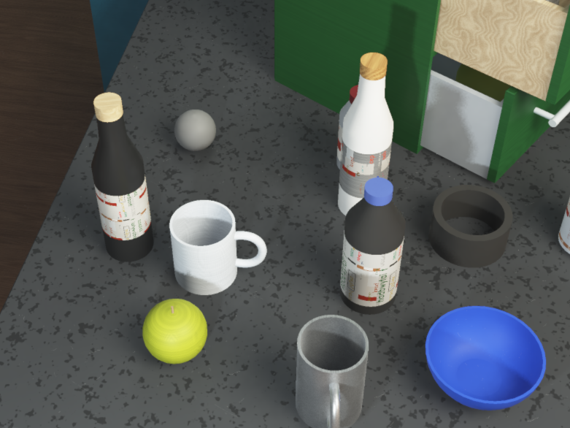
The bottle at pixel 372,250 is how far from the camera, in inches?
Around 41.2 in.
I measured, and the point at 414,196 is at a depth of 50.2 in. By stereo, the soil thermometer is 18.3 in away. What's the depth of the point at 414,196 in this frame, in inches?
The depth is 50.2 in.
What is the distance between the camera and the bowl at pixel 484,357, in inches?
The depth is 43.1 in.
